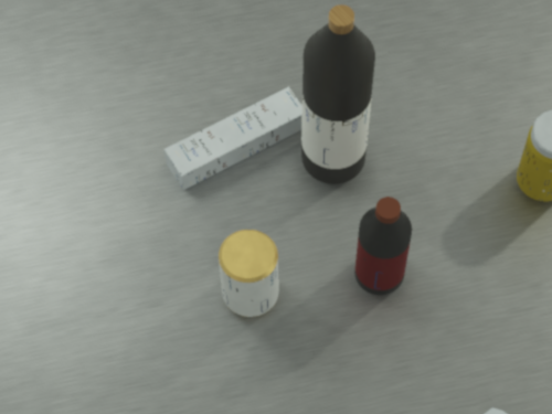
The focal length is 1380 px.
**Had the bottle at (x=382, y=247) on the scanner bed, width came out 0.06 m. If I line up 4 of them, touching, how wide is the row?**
0.24 m.

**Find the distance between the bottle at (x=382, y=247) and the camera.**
About 1.62 m.

